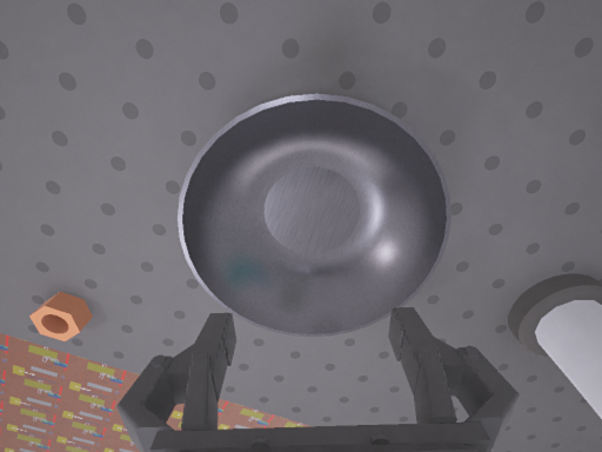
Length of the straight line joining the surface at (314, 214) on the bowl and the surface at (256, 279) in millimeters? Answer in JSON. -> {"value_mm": 74}
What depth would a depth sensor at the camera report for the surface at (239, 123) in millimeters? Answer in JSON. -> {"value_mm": 180}
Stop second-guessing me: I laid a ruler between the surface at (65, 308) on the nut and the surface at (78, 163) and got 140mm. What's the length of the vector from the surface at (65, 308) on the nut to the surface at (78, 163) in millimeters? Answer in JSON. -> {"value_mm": 140}
